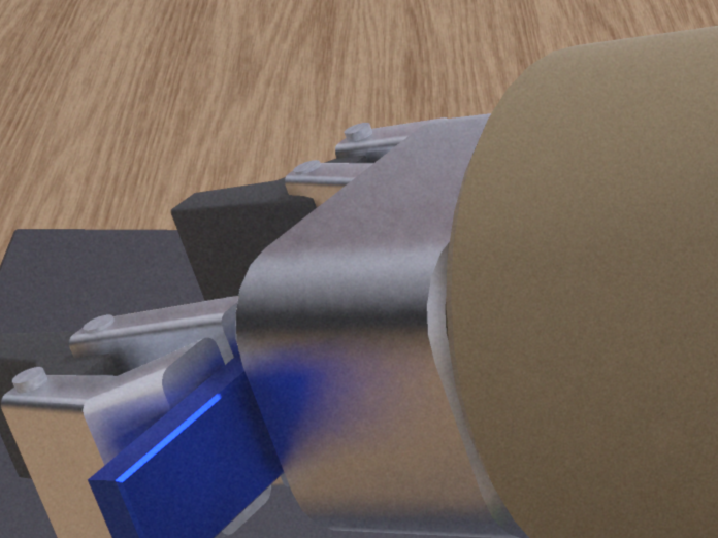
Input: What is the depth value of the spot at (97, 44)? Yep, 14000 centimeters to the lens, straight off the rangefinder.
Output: That 14000 centimeters doesn't fit this picture. I'd estimate 297.8 centimeters.
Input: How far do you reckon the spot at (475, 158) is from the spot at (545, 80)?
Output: 1.4 centimeters
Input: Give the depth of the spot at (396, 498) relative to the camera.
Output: 25.2 centimeters
